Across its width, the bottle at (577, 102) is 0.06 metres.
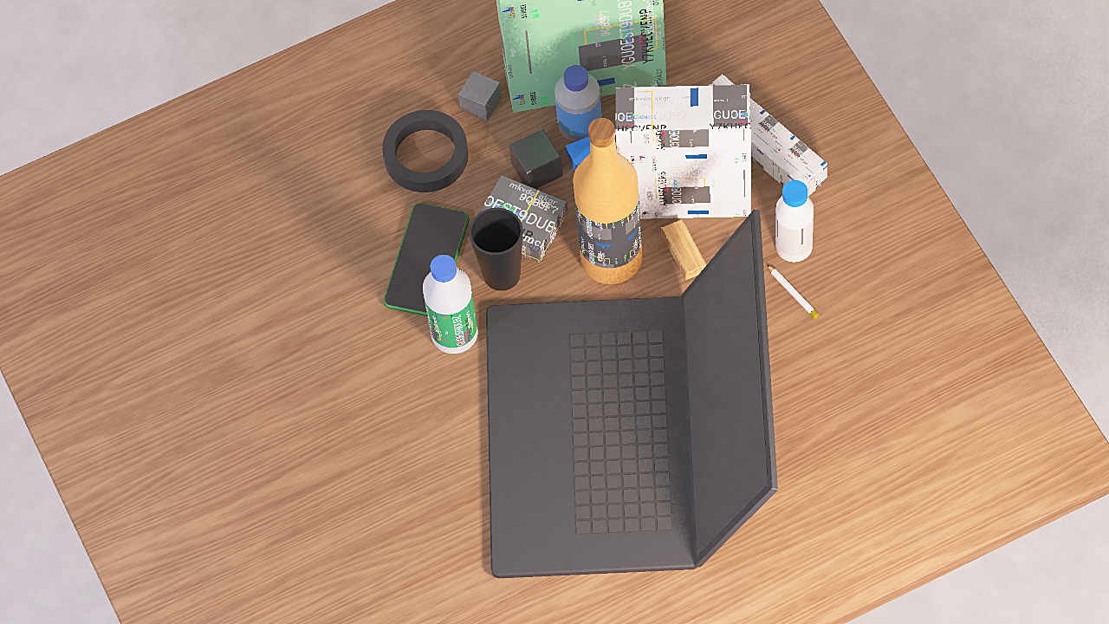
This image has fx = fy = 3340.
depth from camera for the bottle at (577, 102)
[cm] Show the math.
True span ≈ 6.0 cm (your figure)
Edge pixels: (556, 105), (599, 101)
Span in pixels = √((599 − 556)² + (105 − 101)²) = 43 px
Depth = focal length × true span / span in pixels = 3340 × 6.0 / 43 = 466.0 cm
